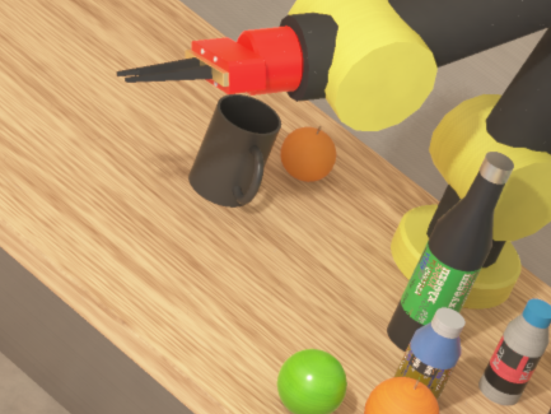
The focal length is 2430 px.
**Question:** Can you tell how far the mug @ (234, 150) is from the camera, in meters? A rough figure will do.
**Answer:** 2.5 meters

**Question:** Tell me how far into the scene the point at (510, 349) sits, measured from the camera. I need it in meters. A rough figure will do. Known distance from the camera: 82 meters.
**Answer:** Roughly 2.4 meters. The 82 meters figure must have the wrong number or unit.

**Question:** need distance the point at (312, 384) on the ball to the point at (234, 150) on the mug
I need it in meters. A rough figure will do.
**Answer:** 0.3 meters

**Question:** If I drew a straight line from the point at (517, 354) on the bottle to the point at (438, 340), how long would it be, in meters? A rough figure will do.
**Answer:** 0.1 meters

